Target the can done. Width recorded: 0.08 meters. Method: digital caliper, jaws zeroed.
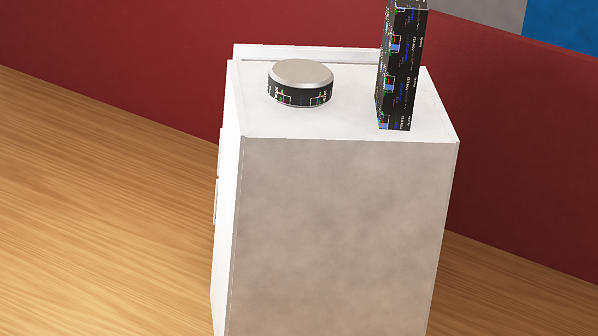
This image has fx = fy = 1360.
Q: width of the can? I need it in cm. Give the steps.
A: Actual size = 8.0 cm (from the question)
No estimate is needed, so the answer is 8.0 cm.
